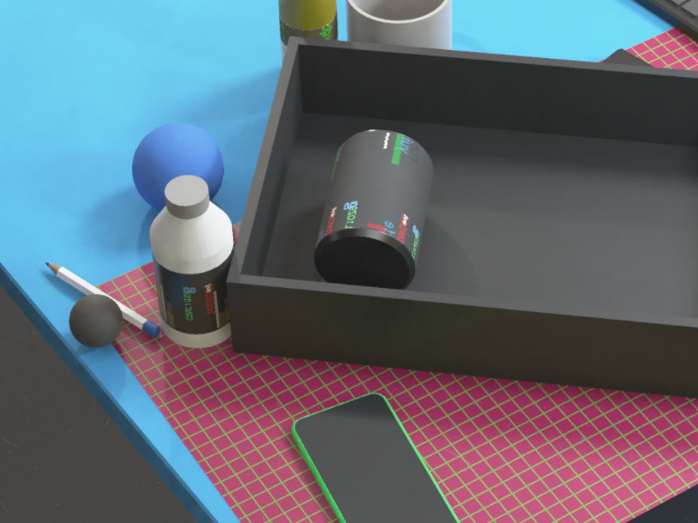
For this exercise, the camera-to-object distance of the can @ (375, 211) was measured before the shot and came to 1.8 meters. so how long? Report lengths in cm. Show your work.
Depth = 180.0 cm (as stated)
Edge pixels: (360, 286), (388, 131)
Size in pixels = √((388 − 360)² + (286 − 131)²) = 158 px
Focal length ≈ 2340 px
True size = depth × size in pixels / focal length = 180.0 × 158 / 2340 = 12.2 cm
